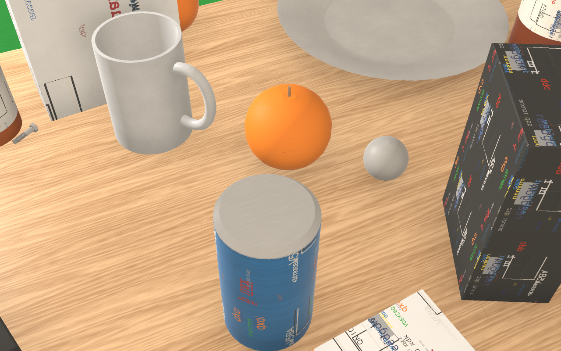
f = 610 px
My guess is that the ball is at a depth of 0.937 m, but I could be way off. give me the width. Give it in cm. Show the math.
Distance ≈ 53.0 cm
Edge pixels: (365, 168), (406, 148)
Apparent size = √((406 - 365)² + (168 - 148)²) = 46 px
Physical size = distance × apparent size / focal length = 53.0 × 46 / 610 = 4.0 cm
